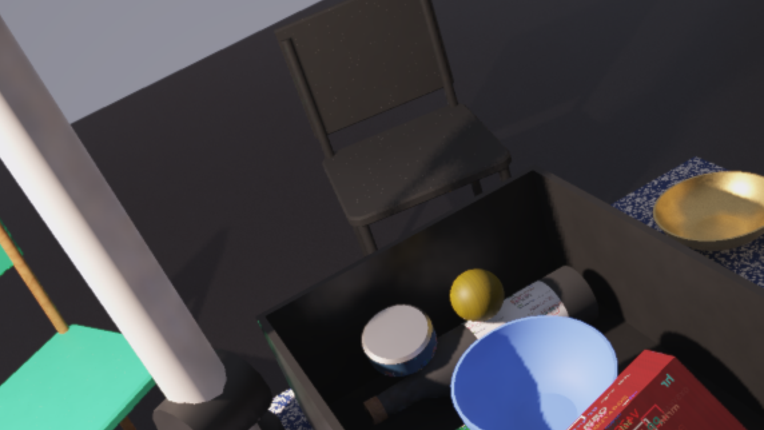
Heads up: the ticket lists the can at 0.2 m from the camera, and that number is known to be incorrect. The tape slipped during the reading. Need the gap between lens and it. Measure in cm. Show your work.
Real size ≈ 8.4 cm
Edges: (367, 356), (432, 324)
Apparent size = √((432 − 367)² + (356 − 324)²) = 72 px
Focal length ≈ 880 px
Depth = focal length × real size / apparent size = 880 × 8.4 / 72 = 102.7 cm
